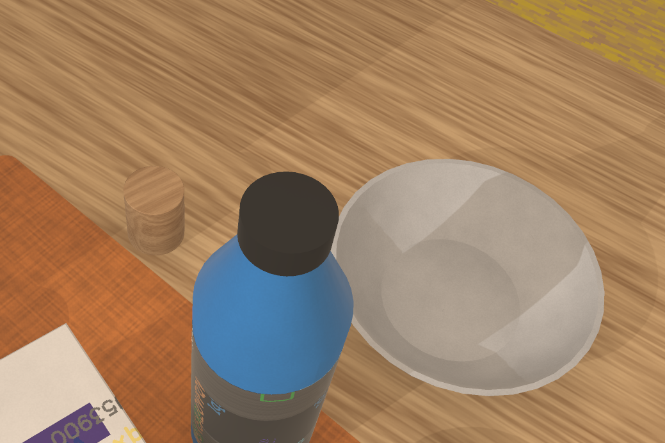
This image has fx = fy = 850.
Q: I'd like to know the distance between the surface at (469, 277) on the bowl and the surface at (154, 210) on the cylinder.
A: Approx. 171 mm.
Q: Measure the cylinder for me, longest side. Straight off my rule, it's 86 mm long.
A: 86 mm.
